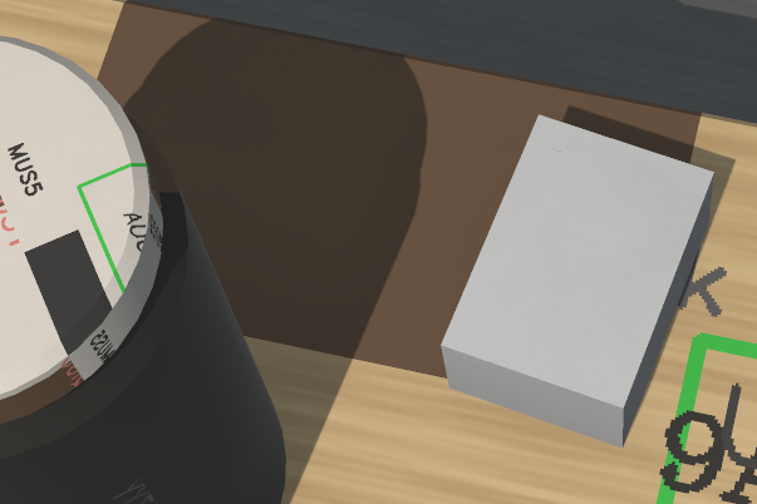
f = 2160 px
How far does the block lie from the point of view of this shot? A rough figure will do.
Roughly 45 centimetres

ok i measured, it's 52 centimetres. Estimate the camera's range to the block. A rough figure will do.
52 centimetres

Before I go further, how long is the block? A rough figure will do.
Roughly 7 centimetres

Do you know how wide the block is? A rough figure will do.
Roughly 5 centimetres

